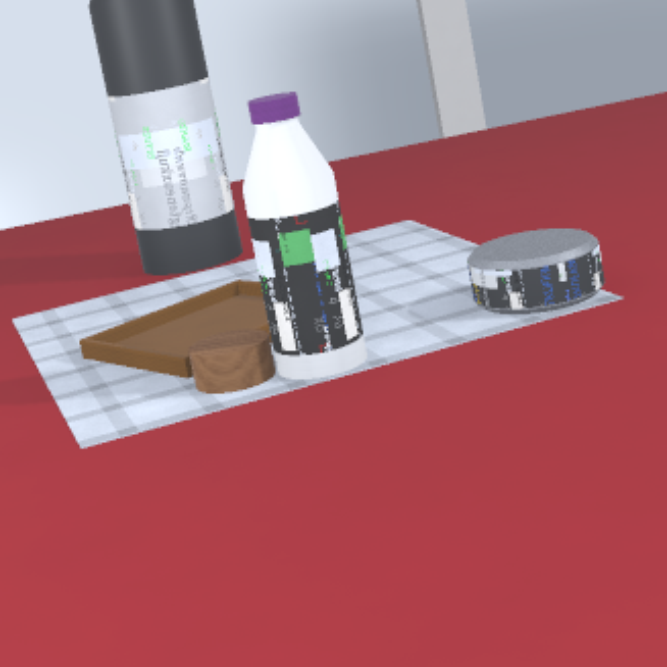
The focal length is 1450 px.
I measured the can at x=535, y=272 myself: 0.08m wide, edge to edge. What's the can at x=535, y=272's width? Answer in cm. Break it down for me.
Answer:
Actual size ≈ 8.0 cm (your figure)
Answer: 8.0 cm
